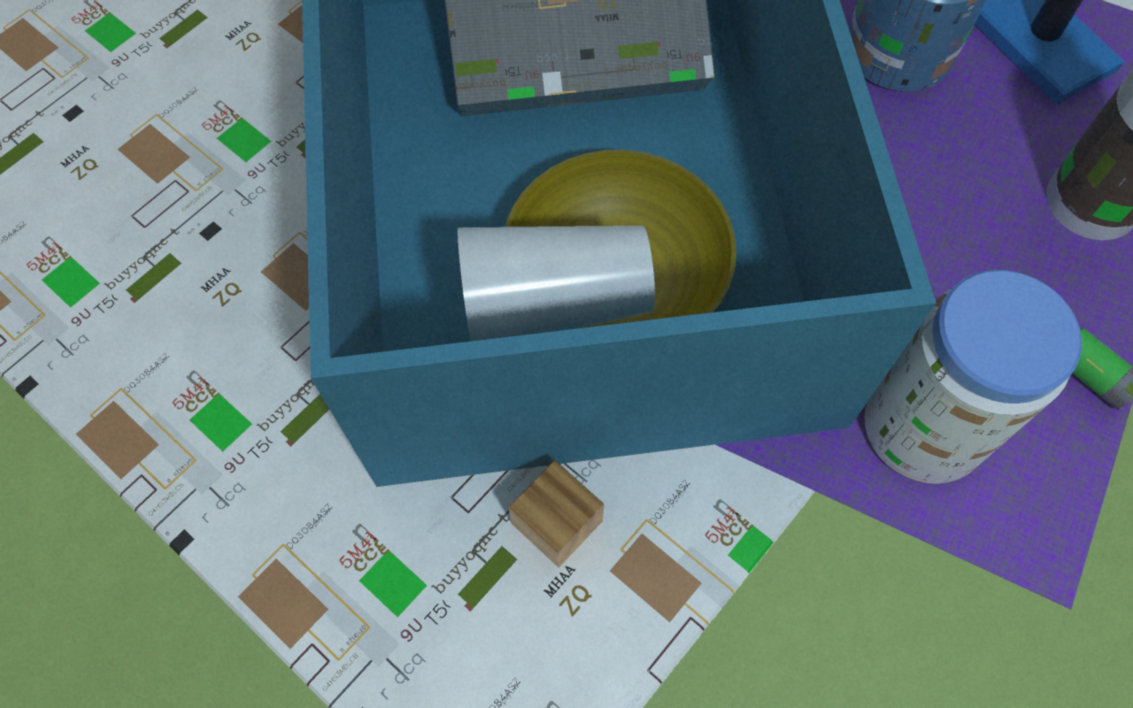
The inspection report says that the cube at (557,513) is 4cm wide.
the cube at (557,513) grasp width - 4cm
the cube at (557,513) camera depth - 51cm
